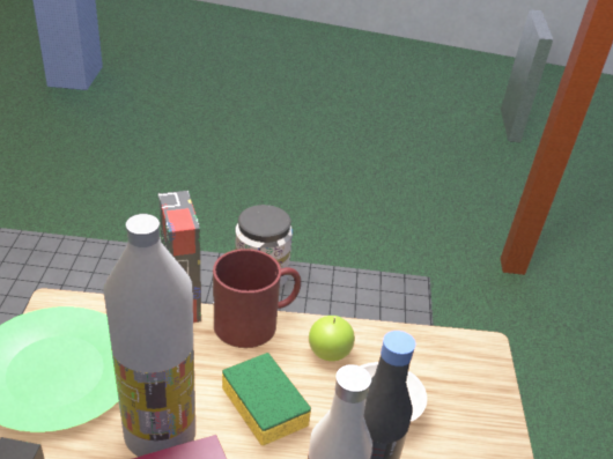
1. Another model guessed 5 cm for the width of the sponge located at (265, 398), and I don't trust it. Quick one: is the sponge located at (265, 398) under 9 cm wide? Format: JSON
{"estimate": true}
